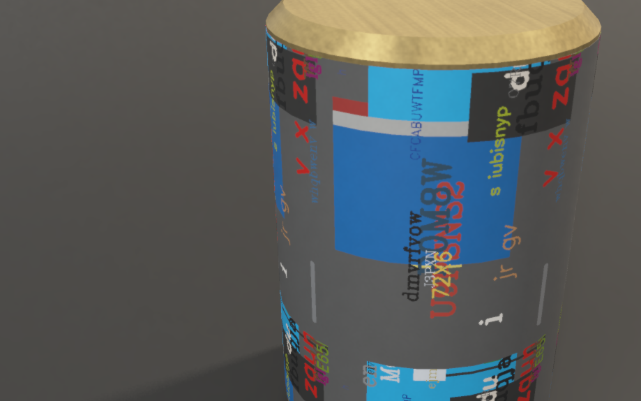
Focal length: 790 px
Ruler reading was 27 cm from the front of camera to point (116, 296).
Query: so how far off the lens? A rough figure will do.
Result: 27 cm
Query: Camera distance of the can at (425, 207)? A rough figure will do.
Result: Roughly 16 cm
